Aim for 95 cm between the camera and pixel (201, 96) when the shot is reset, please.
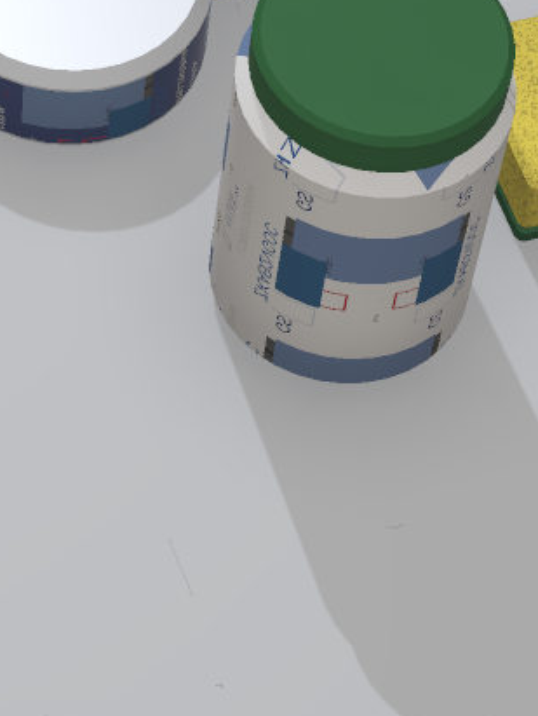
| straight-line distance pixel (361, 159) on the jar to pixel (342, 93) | 1.8 cm |
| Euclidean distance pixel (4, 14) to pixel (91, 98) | 3.5 cm |
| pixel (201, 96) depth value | 98.9 cm |
